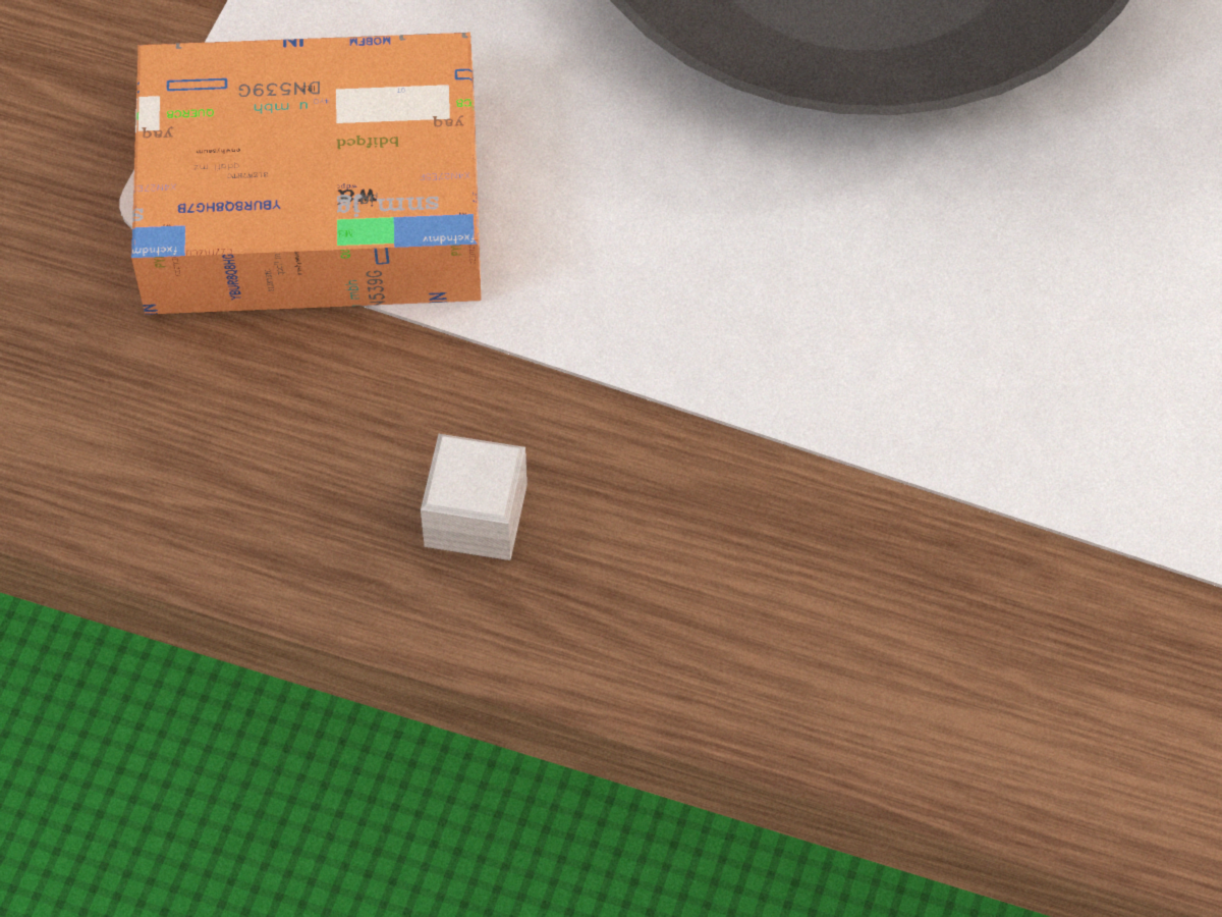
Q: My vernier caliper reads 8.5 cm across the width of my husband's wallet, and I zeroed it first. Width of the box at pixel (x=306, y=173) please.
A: 8.6 cm
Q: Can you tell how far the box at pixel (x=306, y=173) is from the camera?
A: 78.5 cm
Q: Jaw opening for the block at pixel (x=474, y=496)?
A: 2.3 cm
